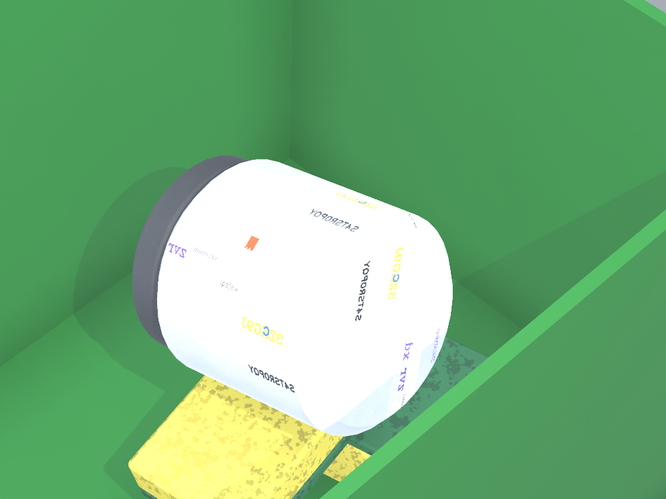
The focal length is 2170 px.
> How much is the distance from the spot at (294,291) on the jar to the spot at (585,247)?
17.3 cm
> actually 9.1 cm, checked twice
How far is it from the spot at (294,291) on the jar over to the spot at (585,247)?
9.1 cm
